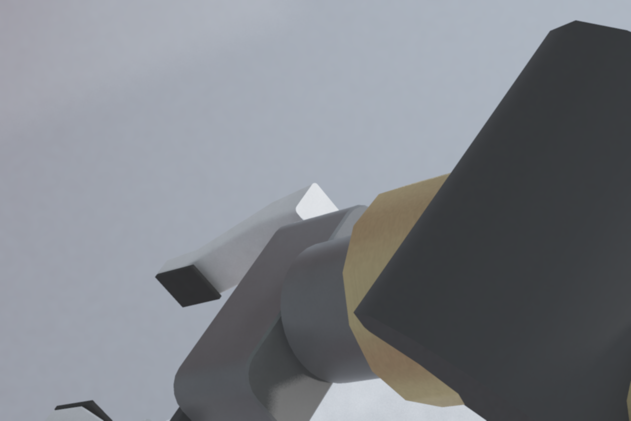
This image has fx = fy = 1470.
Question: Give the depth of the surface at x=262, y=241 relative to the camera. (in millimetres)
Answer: Looks like 627 millimeters.

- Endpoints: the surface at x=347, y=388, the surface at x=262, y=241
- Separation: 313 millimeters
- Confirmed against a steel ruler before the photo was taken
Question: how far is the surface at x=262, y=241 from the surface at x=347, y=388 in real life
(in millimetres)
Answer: 313 millimeters

